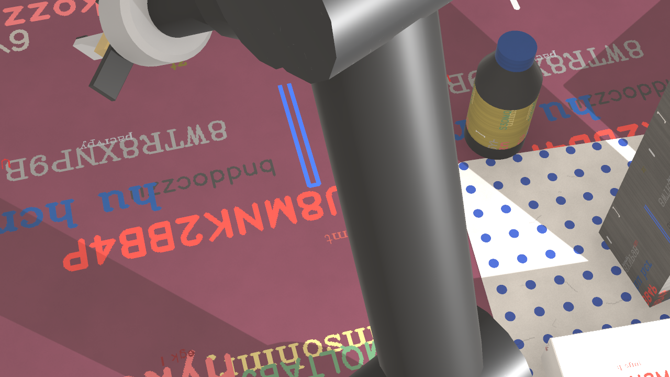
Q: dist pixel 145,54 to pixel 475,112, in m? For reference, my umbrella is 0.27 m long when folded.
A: 0.293
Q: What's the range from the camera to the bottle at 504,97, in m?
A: 0.804
